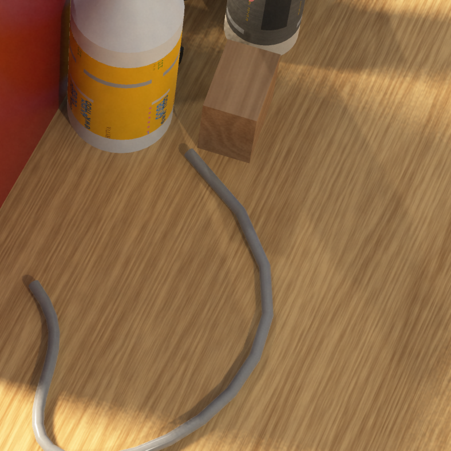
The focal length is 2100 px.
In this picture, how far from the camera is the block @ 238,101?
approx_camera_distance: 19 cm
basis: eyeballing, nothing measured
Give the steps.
Real size ~ 6.7 cm
Edge pixels: (220, 154), (255, 47)
Apparent size = sqrt((255 - 220)**2 + (154 - 47)**2) = 113 px
Distance = focal length * real size / apparent size = 2100 * 6.7 / 113 = 124.5 cm
